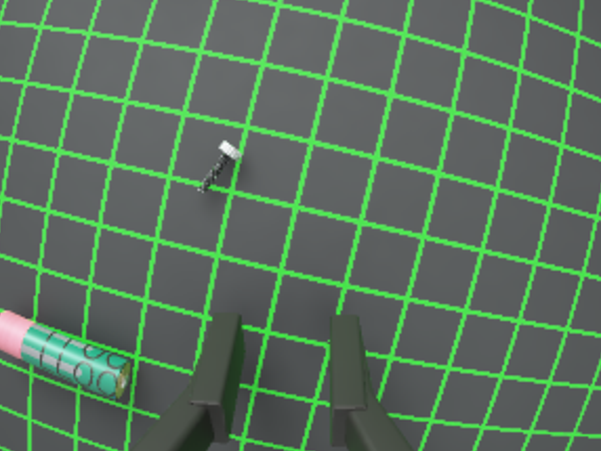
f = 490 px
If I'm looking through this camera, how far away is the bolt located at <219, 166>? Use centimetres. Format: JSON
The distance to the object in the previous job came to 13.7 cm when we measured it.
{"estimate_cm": 14.6}
